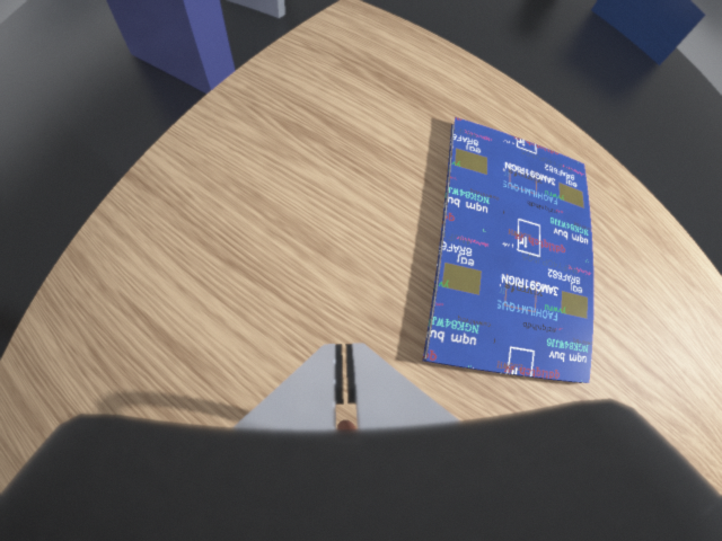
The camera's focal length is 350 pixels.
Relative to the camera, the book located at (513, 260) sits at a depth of 27 cm.
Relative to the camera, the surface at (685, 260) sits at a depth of 32 cm.
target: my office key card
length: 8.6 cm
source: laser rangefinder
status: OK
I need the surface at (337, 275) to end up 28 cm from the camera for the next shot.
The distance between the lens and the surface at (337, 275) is 27 cm.
